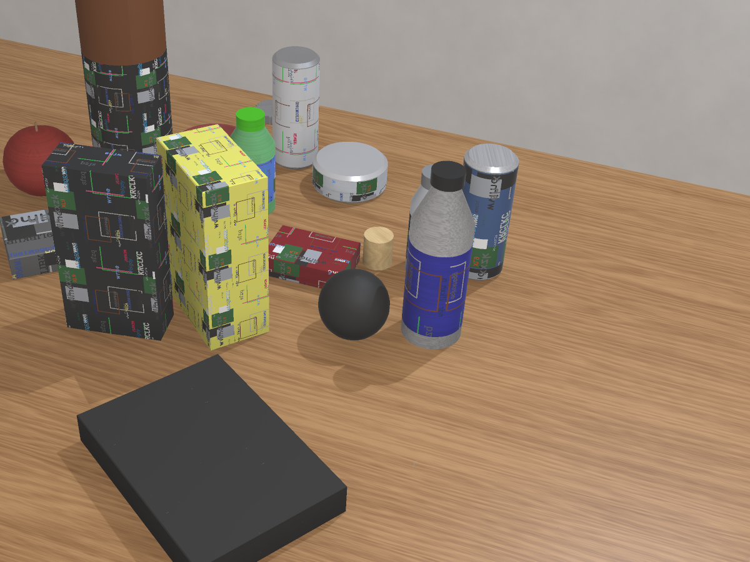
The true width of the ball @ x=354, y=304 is 65 millimeters.
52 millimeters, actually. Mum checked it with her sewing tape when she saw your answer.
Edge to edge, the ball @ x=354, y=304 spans 52 millimeters.
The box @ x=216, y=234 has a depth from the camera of 710 millimeters.
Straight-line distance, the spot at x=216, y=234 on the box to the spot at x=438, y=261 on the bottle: 155 millimeters.
